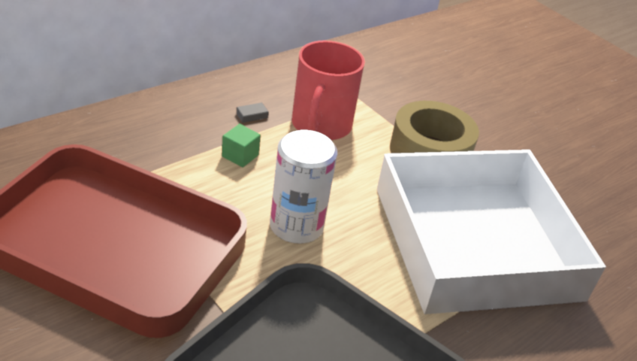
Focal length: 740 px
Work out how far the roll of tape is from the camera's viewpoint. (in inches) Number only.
41
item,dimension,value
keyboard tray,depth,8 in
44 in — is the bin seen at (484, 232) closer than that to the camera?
Yes.
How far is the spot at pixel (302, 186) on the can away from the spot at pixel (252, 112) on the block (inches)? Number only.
10
